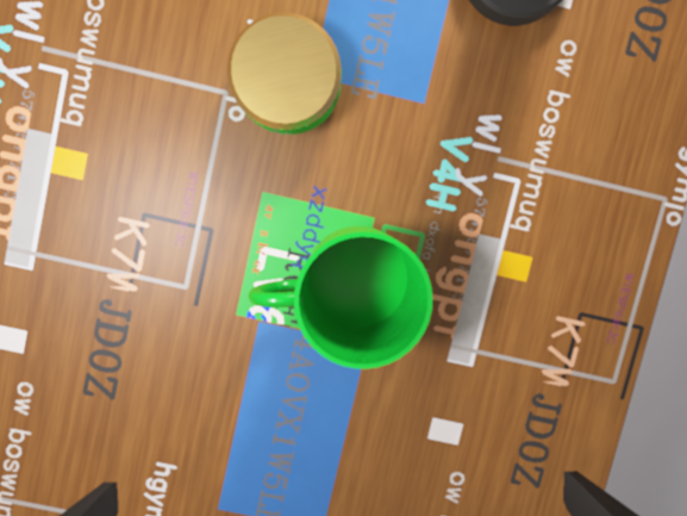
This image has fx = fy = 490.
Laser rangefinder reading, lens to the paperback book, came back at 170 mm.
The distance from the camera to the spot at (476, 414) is 428 mm.
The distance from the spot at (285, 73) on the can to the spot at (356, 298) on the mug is 185 mm.
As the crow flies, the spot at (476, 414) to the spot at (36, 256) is 392 mm.
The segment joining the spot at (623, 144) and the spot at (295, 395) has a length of 346 mm.
